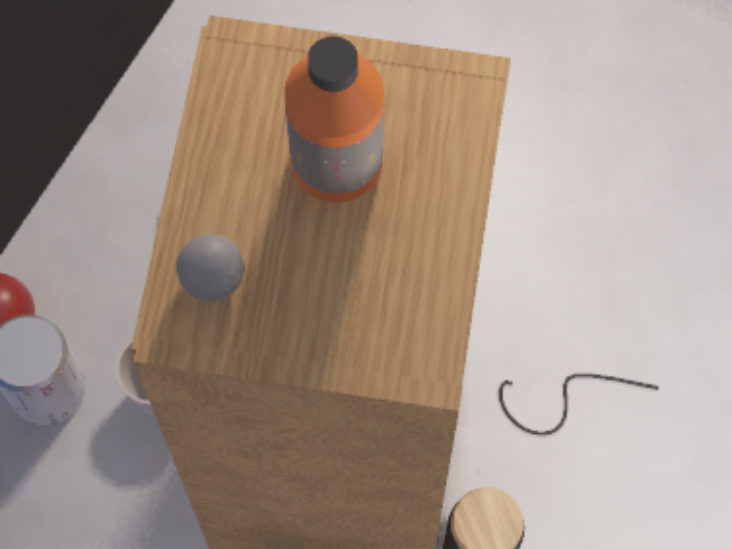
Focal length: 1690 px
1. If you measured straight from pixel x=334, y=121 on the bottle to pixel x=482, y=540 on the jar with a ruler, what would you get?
0.521 m
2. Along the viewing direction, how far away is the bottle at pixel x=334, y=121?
1.012 m
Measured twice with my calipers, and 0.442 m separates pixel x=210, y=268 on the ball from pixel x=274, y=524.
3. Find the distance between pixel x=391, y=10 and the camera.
1.778 m
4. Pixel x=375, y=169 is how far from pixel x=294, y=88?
0.099 m
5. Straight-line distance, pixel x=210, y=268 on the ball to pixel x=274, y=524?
0.442 m
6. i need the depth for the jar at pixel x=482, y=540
1.412 m
